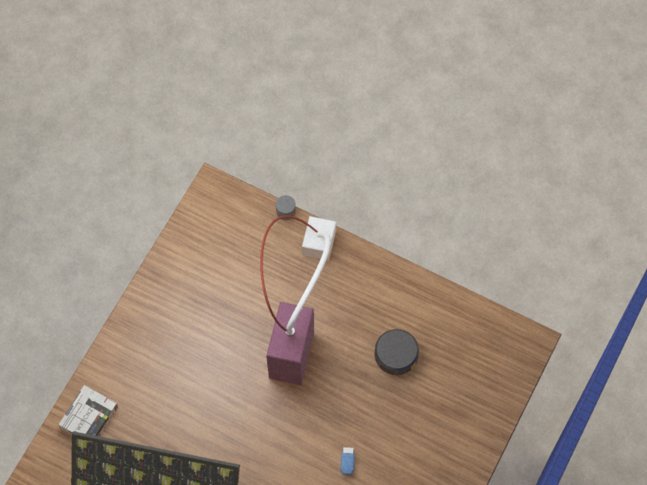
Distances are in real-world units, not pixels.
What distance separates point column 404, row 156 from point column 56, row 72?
Roughly 3.2 ft.
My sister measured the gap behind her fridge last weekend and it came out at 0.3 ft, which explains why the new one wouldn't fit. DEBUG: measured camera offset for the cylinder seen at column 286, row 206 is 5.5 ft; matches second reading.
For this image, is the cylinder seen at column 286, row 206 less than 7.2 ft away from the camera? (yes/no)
yes
